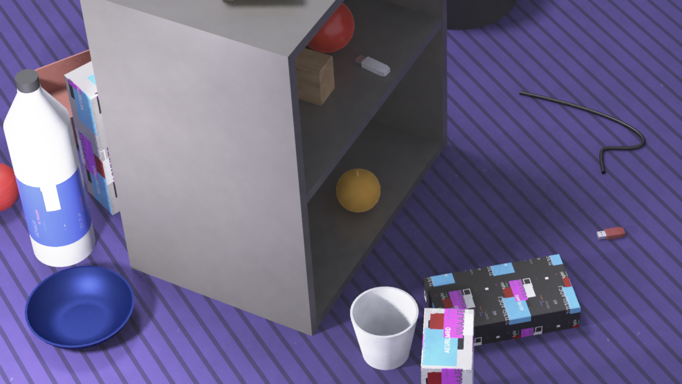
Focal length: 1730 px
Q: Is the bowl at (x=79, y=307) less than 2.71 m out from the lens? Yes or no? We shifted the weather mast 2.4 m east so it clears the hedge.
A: yes
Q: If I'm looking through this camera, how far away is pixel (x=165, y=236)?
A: around 2.32 m
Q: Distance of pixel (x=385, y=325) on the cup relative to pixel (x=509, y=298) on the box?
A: around 0.17 m
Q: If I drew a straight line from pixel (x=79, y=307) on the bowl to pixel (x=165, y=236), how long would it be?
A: around 0.16 m
